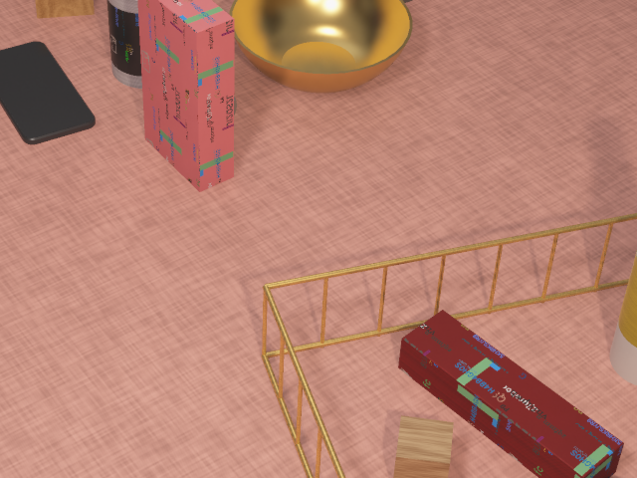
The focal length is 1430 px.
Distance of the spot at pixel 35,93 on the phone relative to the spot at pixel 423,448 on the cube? Straight line: 57.1 centimetres.
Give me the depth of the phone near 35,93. Approximately 138.3 centimetres.
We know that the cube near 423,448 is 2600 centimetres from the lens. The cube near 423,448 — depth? That 2600 centimetres doesn't fit this picture. I'd estimate 104.2 centimetres.
